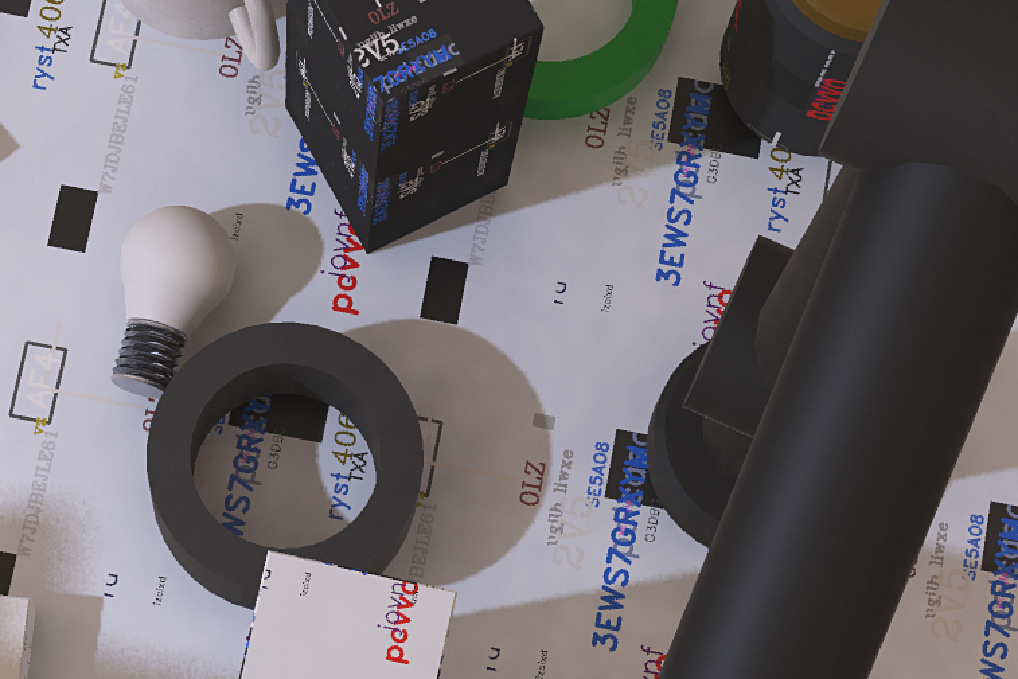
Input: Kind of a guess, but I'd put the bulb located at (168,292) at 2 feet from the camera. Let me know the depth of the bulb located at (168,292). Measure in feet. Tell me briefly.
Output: Maybe 4.1 feet.
